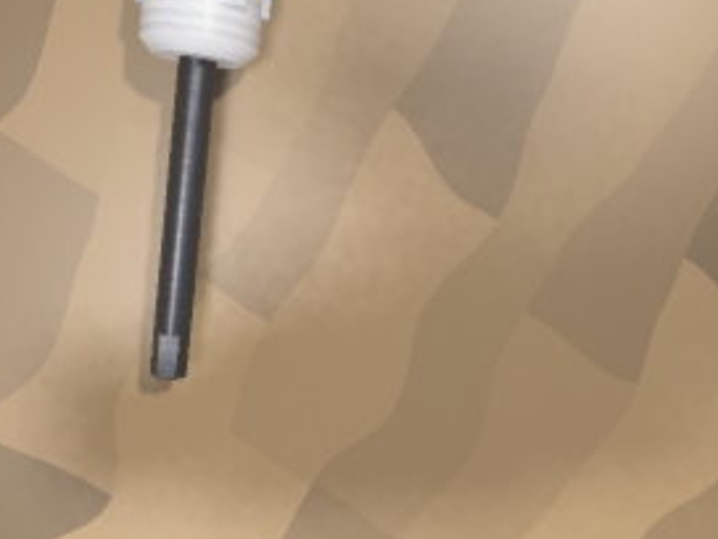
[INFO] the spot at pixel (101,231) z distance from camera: 21.8 centimeters
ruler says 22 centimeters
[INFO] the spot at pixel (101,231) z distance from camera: 22 centimeters
